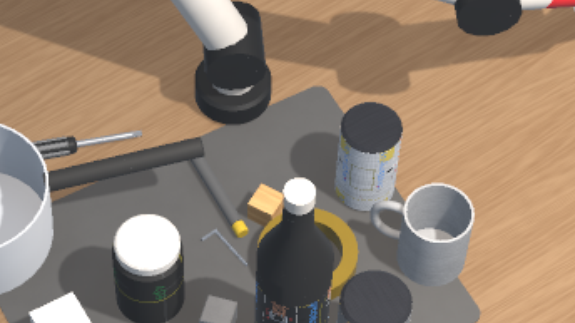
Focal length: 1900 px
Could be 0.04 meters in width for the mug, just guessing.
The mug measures 0.09 meters across.
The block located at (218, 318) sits 2 meters from the camera.
